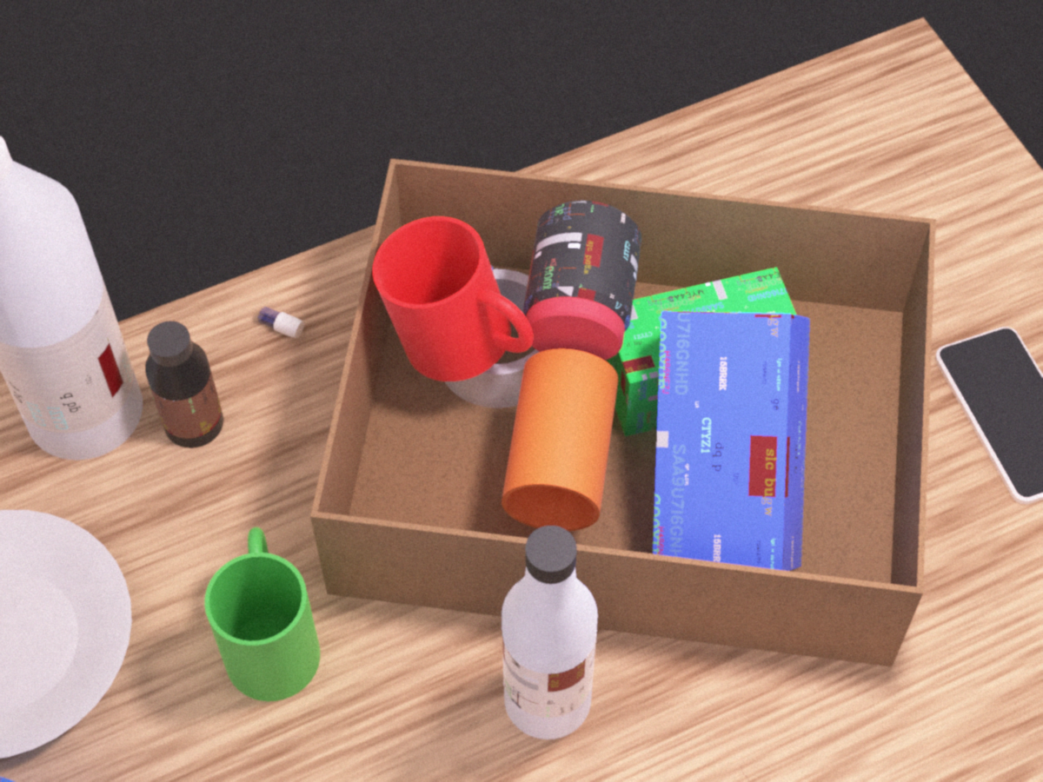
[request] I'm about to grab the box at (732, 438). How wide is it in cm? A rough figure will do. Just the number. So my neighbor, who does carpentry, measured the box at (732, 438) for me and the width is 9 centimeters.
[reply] 9
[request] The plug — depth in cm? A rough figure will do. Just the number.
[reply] 125
